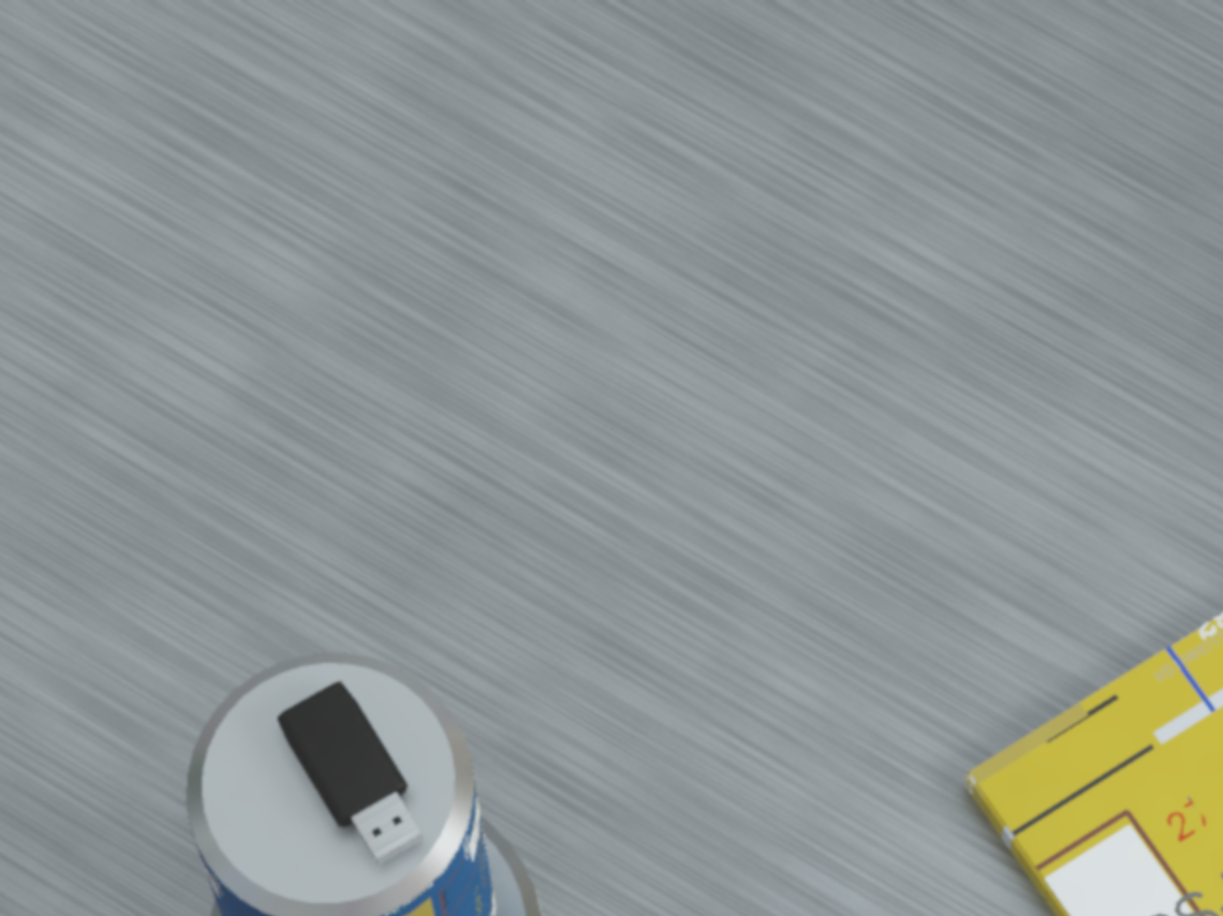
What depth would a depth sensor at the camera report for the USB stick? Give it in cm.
114.7 centimetres

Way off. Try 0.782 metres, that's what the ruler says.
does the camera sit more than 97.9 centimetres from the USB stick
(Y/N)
N

